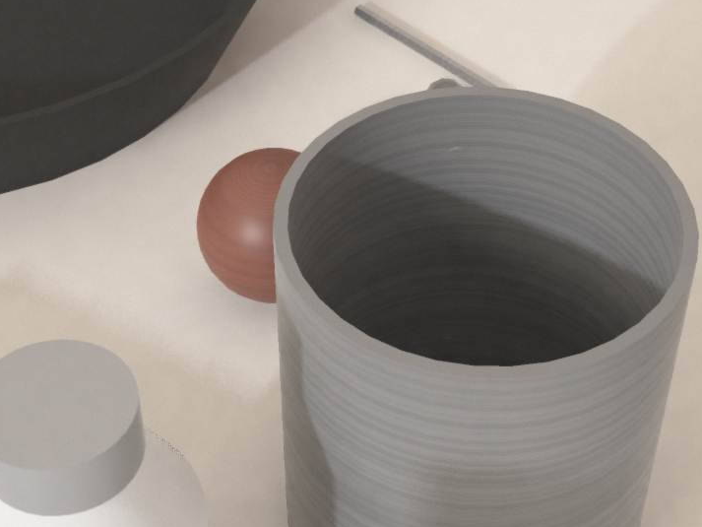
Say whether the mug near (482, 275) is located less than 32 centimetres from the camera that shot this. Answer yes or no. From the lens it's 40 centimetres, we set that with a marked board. no
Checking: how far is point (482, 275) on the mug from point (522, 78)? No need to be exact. 14 centimetres
